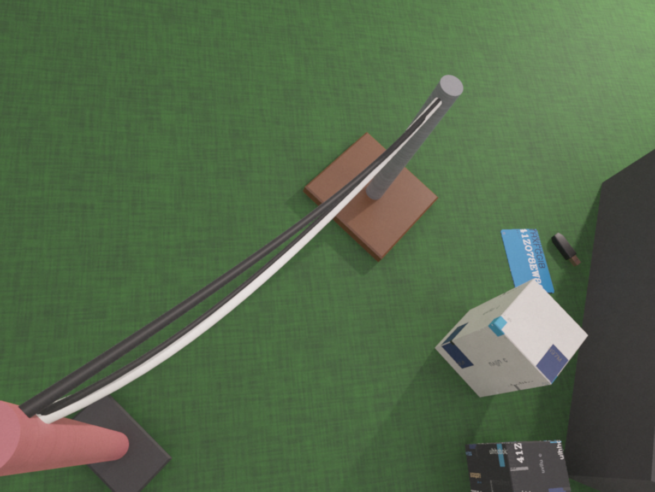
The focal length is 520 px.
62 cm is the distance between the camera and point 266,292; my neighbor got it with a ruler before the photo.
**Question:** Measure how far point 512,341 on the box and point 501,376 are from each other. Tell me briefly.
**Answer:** A string stretched from point 512,341 on the box to point 501,376 would measure 7.3 cm.

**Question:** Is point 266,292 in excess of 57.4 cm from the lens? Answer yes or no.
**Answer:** Yes

